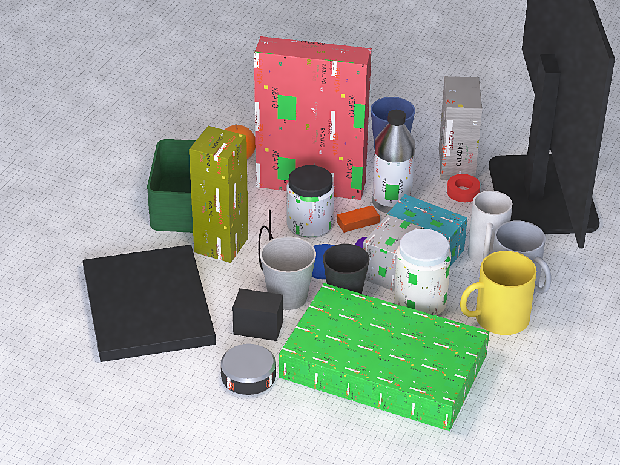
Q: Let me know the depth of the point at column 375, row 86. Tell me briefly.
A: Roughly 10 feet from the viewpoint.
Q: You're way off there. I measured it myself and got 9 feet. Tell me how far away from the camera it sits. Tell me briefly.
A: 9 feet from the camera.
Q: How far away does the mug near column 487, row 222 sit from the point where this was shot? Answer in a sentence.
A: The depth is 8 feet.
